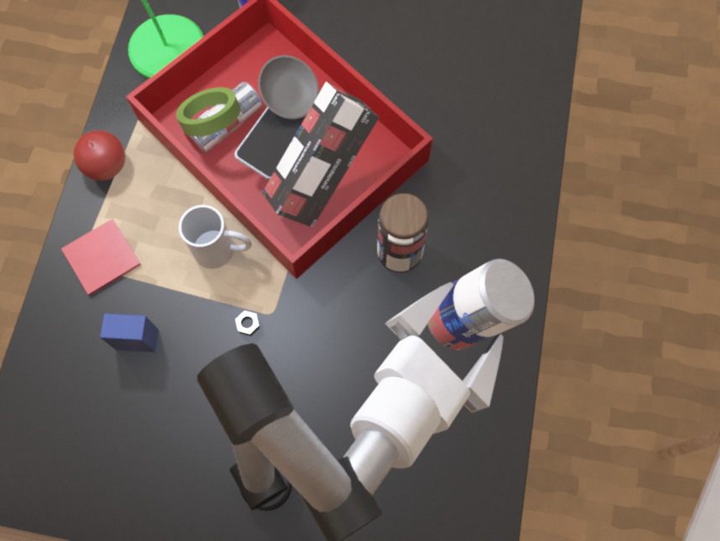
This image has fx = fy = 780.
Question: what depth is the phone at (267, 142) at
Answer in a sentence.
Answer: The distance between the lens and the phone at (267, 142) is 125.4 centimetres.

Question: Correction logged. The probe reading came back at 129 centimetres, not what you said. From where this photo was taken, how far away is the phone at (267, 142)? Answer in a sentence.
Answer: Measured from the camera, the phone at (267, 142) is 129 centimetres away.

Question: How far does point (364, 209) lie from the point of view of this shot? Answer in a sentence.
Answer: The camera sees point (364, 209) at a depth of 127 centimetres.

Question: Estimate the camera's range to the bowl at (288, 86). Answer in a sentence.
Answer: The bowl at (288, 86) is at a depth of 132.1 centimetres.

